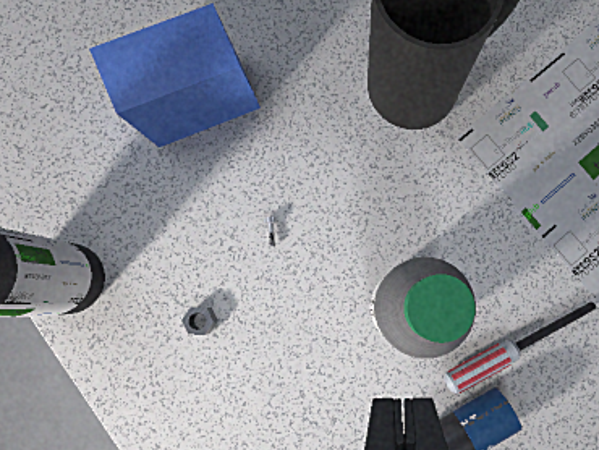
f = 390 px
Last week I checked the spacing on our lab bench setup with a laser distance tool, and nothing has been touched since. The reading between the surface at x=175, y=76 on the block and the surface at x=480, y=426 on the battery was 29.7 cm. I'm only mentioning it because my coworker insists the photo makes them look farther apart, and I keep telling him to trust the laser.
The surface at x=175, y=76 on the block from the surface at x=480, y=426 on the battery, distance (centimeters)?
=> 29.7 cm
